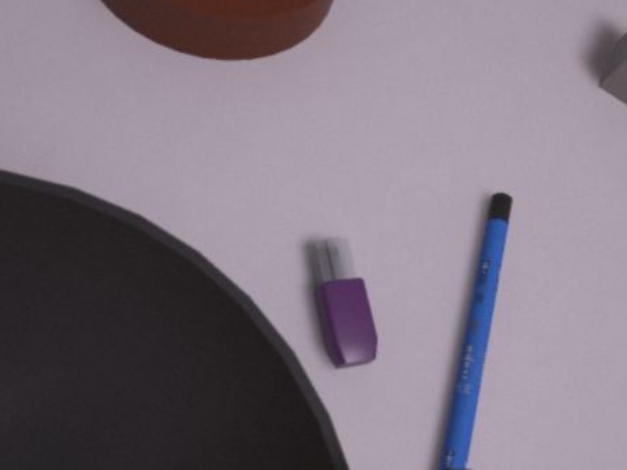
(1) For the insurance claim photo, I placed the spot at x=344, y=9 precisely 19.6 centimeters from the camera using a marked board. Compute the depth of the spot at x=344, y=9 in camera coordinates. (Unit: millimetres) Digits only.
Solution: 196
